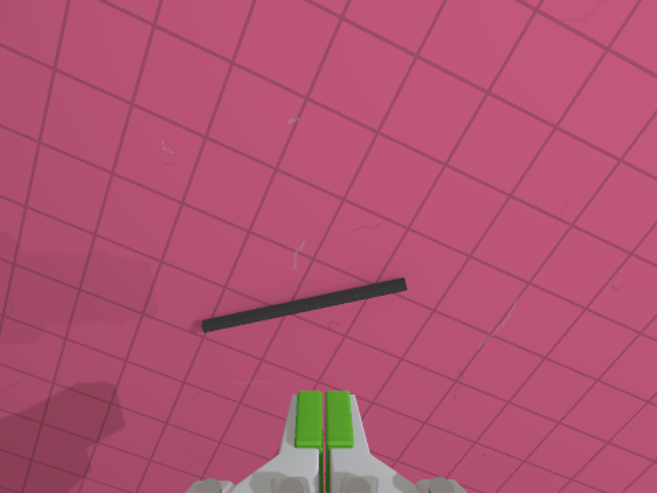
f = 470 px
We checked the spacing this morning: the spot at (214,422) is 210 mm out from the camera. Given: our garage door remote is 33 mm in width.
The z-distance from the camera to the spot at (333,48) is 146 mm.
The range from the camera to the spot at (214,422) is 210 mm.
